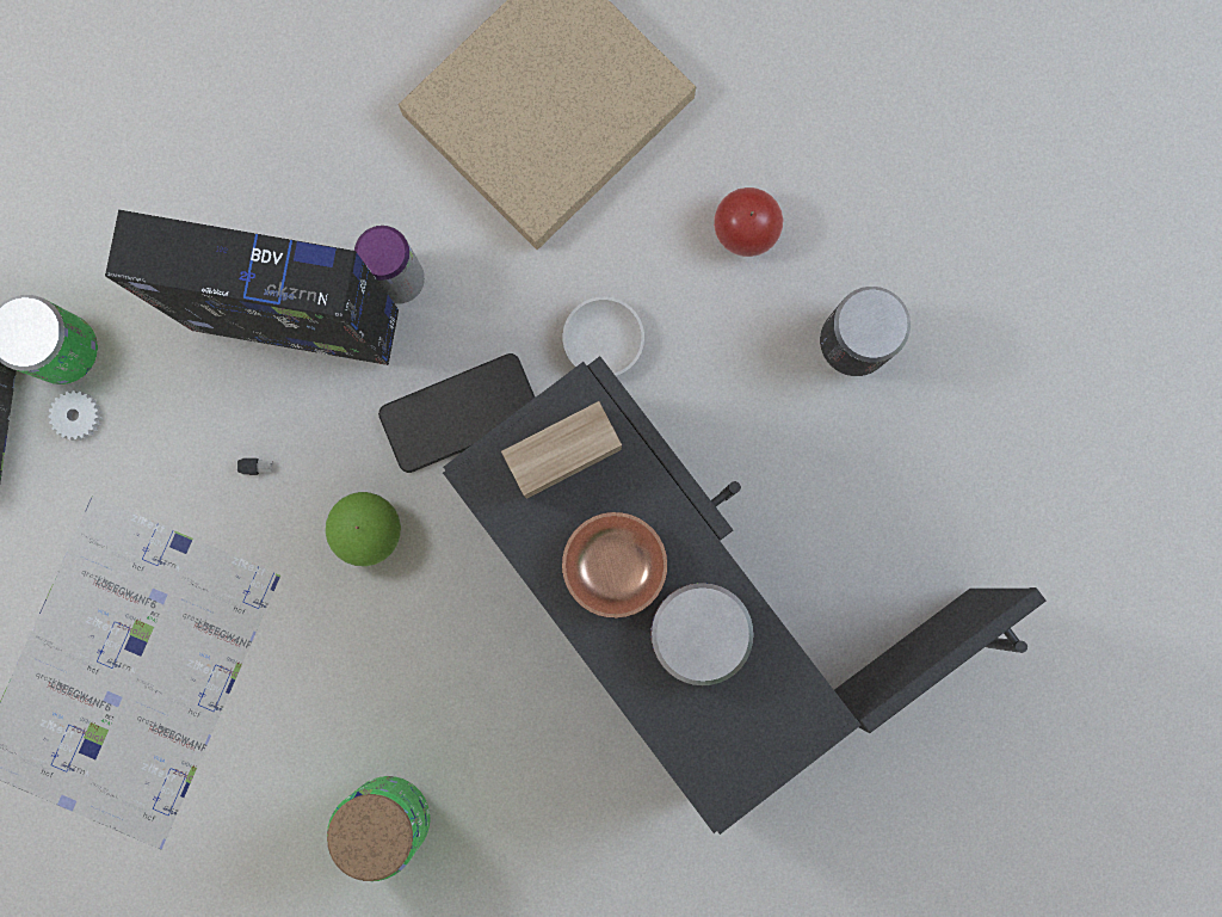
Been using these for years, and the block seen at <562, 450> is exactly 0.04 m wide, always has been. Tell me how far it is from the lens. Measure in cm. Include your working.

Real size = 4.0 cm (your figure)
Opposite edges: (550, 426), (574, 473)
Size in pixels = √((574 - 550)² + (473 - 426)²) = 53 px
Focal length ≈ 1610 px
Distance = focal length · real size / size in pixels = 1610 · 4.0 / 53 = 121.5 cm
